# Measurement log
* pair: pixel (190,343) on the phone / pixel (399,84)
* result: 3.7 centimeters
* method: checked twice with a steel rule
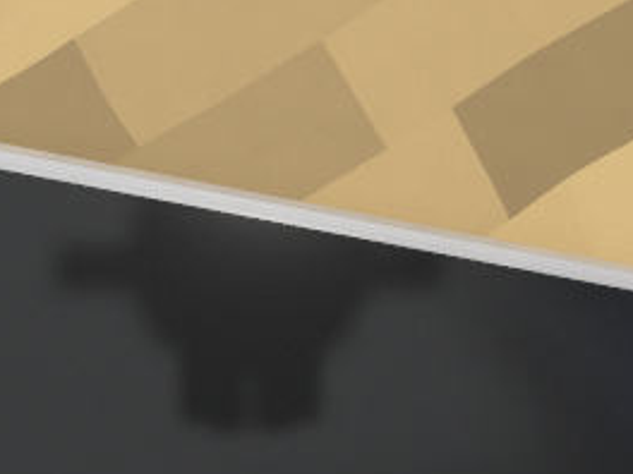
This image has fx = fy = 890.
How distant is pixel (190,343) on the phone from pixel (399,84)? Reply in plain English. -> 3.7 centimeters
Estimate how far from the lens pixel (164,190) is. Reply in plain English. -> Depth: 9.5 centimeters.
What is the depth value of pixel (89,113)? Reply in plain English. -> The depth is 9.9 centimeters.
